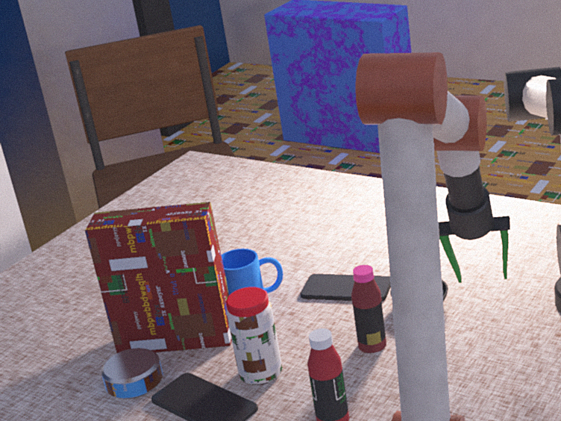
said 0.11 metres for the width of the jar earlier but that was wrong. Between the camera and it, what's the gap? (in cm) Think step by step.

Real size ≈ 6.2 cm
Endpoints: (232, 340), (275, 331)
Size in pixels = sqrt((275 - 232)^2 + (340 - 331)^2) = 44 px
Focal length ≈ 1000 px
Depth = focal length * real size / size in pixels = 1000 * 6.2 / 44 = 140.9 cm
